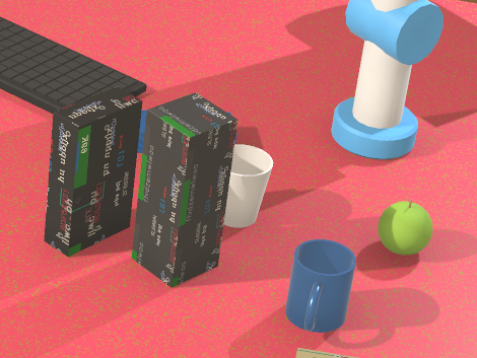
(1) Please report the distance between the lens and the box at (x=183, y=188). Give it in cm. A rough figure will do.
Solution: 170 cm
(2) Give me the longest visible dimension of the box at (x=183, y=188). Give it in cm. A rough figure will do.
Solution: 21 cm
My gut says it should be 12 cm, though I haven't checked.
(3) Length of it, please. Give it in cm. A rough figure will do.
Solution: 21 cm
